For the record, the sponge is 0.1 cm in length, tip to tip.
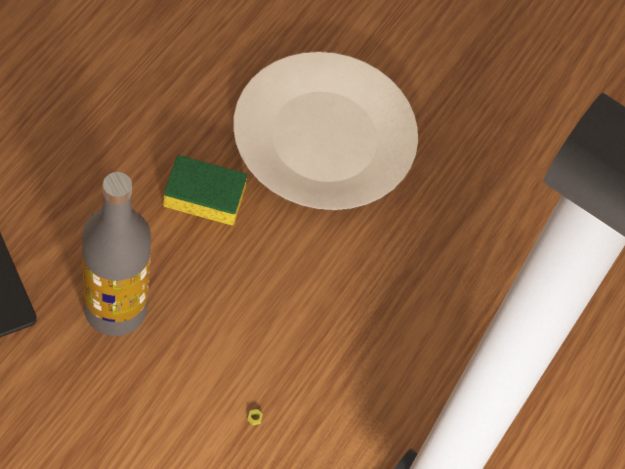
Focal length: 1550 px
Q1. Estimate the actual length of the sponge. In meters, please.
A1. I think there's been a mix-up: it looks like 0.1 m, not 0.1 cm.

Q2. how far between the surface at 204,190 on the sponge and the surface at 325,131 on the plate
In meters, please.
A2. approximately 0.2 m

